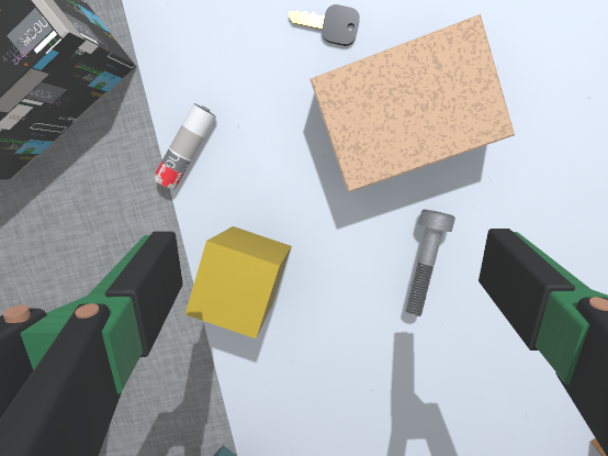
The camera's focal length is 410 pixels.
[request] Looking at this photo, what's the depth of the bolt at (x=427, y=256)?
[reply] 230 millimeters
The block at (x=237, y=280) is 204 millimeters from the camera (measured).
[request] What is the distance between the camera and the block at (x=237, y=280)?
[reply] 204 millimeters
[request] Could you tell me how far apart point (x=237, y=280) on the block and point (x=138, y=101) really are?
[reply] 129 millimeters
